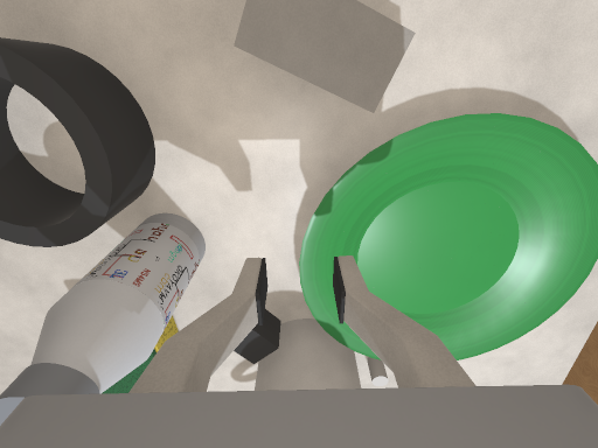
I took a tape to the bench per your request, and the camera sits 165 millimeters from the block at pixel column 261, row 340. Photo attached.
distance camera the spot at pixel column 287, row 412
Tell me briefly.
It's 46 millimeters away.

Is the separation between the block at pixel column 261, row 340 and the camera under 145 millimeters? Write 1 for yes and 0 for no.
0

